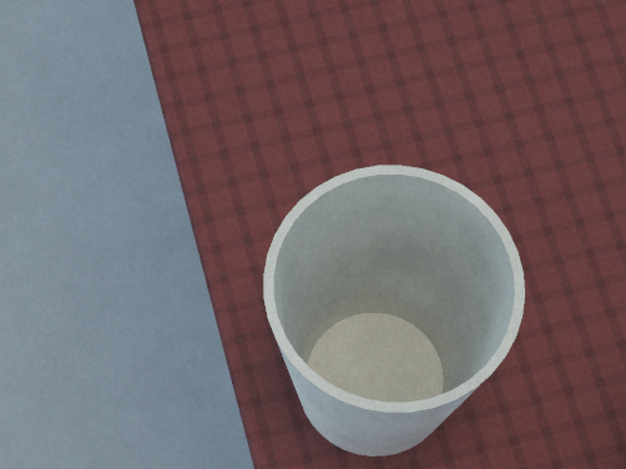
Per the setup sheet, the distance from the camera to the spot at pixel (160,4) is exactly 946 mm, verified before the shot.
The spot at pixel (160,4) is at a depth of 946 mm.
